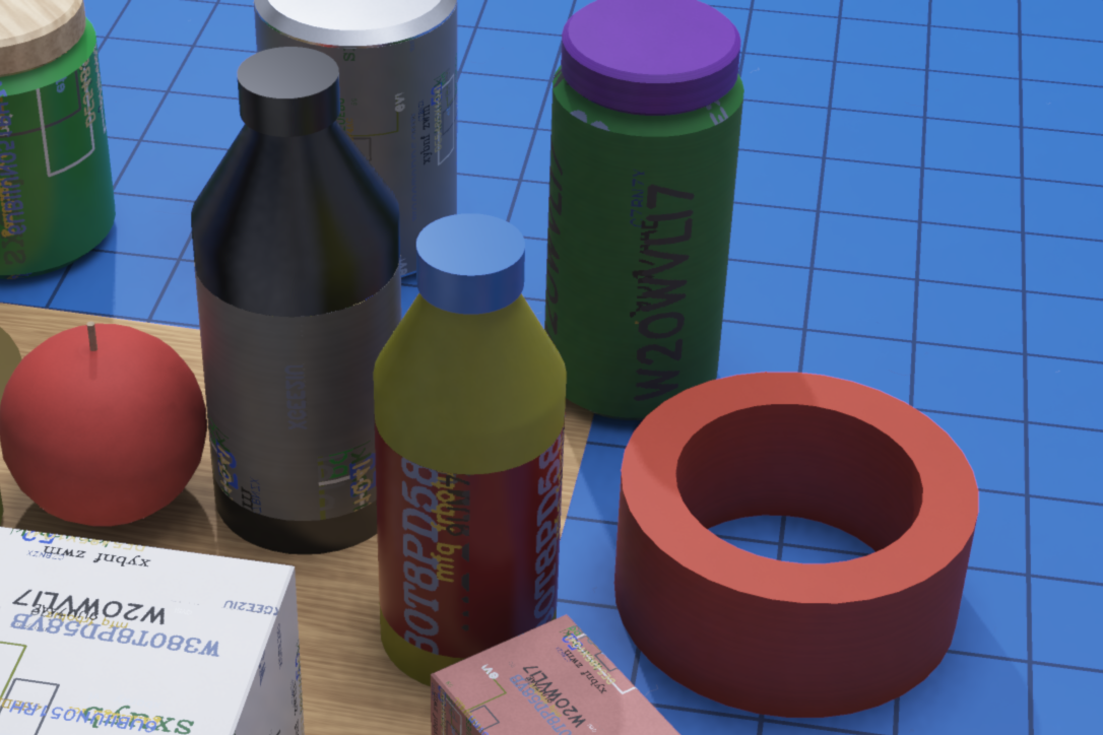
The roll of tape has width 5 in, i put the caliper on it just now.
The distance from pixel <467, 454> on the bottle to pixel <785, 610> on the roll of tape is 5 in.
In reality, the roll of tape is 5 in wide.
